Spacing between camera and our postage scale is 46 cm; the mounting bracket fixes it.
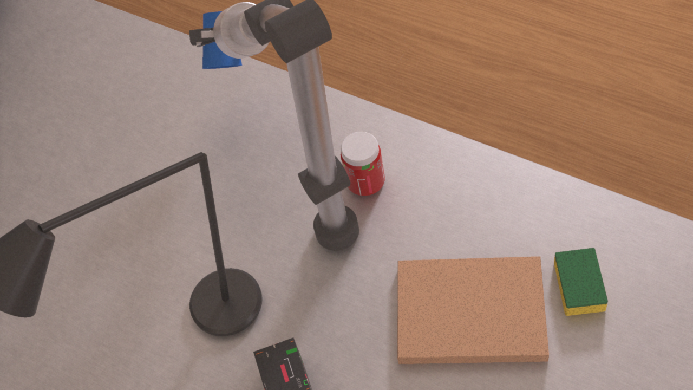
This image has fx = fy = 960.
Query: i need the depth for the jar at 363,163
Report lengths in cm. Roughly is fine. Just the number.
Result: 154
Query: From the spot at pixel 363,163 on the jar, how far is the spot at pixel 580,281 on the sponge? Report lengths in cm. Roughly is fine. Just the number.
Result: 39
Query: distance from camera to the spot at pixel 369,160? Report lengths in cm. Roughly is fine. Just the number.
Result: 154
